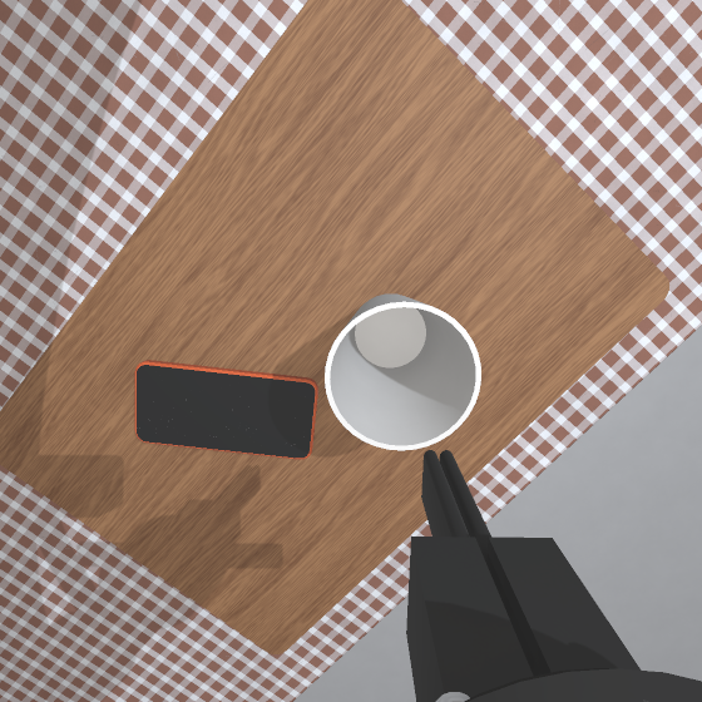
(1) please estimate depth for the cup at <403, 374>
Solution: Measured from the camera, the cup at <403, 374> is 0.368 meters away.
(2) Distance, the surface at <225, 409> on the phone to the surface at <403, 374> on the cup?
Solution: Measured in 3D, the distance from the surface at <225, 409> on the phone to the surface at <403, 374> on the cup is 0.142 meters.
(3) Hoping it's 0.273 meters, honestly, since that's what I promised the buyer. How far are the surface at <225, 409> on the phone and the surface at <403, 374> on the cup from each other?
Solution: Straight-line distance, the surface at <225, 409> on the phone to the surface at <403, 374> on the cup: 0.142 meters.
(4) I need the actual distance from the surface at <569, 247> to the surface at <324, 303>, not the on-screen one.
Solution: The 3D distance between the surface at <569, 247> and the surface at <324, 303> comes to 0.185 meters.
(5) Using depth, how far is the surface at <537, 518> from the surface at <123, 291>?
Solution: The segment joining the surface at <537, 518> and the surface at <123, 291> has a length of 1.253 meters.
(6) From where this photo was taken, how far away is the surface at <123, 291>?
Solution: The depth of the surface at <123, 291> is 0.374 meters.
